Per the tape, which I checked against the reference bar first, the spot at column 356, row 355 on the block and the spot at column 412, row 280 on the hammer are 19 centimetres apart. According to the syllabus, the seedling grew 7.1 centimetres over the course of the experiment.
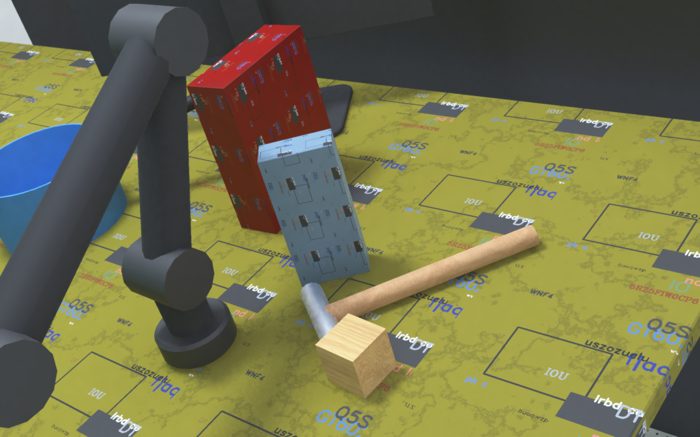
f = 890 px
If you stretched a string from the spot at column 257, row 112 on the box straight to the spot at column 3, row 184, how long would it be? About 61 centimetres.
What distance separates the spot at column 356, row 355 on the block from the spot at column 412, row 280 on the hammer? 19 centimetres.
